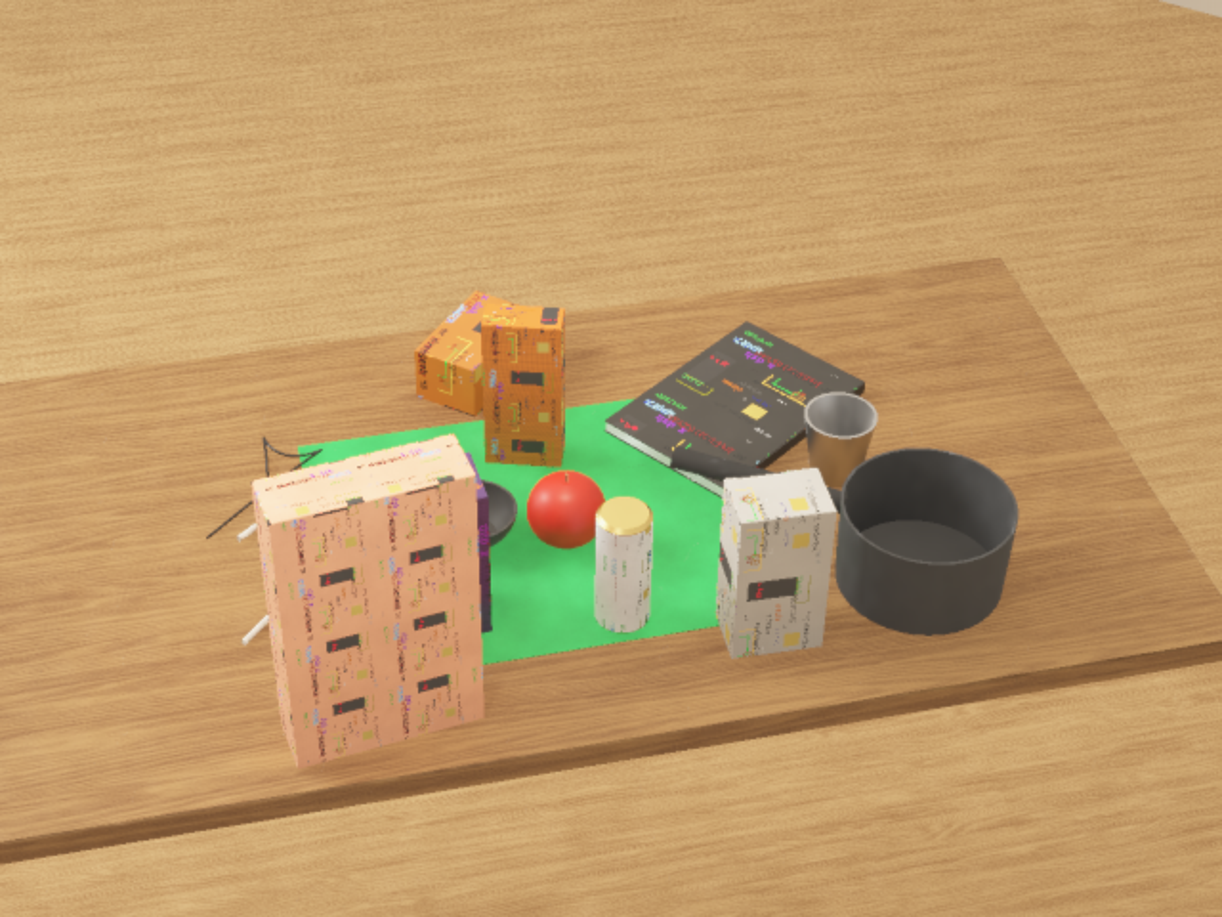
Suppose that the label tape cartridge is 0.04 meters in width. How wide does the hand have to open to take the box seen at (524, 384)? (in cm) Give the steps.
Depth ≈ 213.2 cm
Edges: (484, 385), (564, 385)
Span in pixels = 564 - 484 = 80 px
Focal length ≈ 2110 px
Actual span = depth × span in pixels / focal length = 213.2 × 80 / 2110 = 8.1 cm
